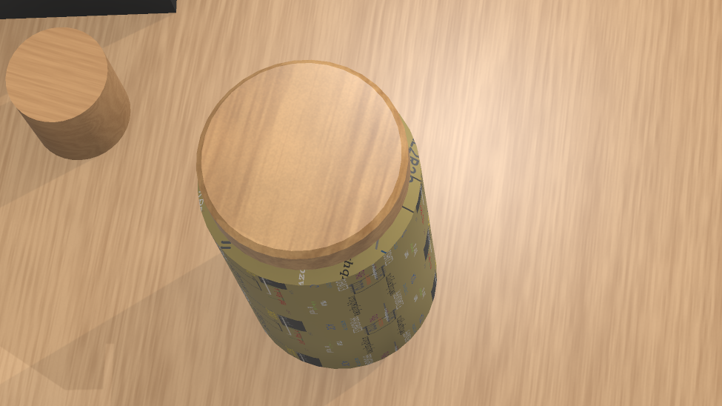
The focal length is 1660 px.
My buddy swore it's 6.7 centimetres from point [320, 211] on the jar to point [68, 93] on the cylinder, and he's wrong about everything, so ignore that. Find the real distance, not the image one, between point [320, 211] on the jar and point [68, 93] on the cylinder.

16.6 centimetres

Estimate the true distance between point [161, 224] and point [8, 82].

8.1 centimetres

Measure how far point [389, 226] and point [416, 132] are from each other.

14.7 centimetres

